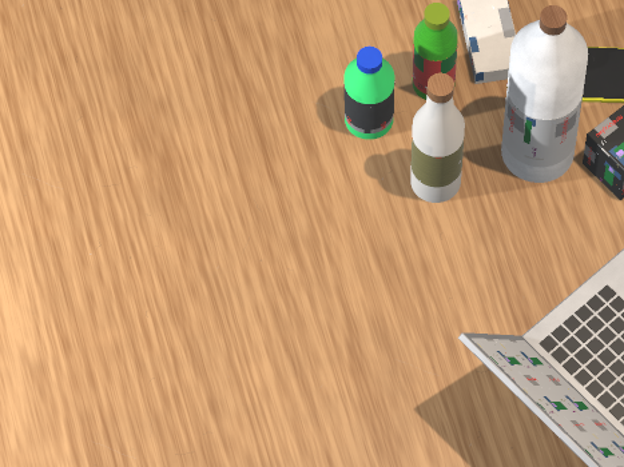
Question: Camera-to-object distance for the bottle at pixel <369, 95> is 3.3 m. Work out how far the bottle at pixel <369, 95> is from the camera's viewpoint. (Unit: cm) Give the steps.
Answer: Distance from the camera = 330.0 cm (your figure)
So the depth is 330.0 cm.
